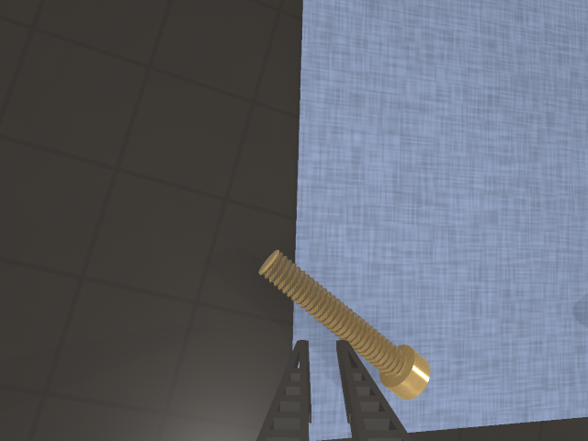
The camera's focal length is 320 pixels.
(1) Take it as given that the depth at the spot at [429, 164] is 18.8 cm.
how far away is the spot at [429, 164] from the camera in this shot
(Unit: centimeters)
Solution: 18.8 cm.
